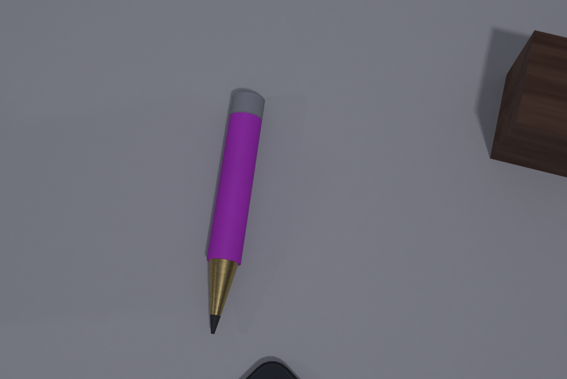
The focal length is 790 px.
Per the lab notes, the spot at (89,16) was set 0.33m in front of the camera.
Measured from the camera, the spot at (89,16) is 0.33m away.
